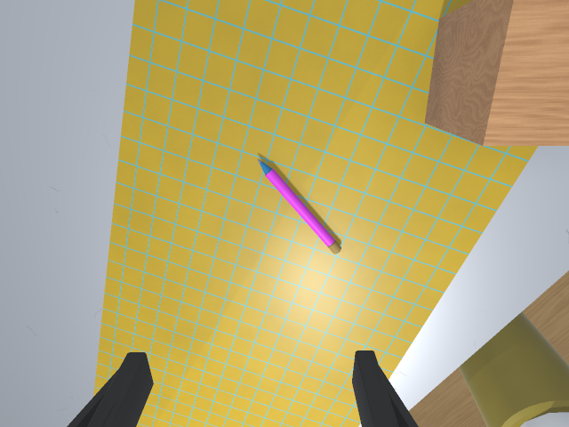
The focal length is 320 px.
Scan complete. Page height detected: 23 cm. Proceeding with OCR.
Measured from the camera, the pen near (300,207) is 22.1 cm away.
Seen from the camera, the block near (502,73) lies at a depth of 11.6 cm.
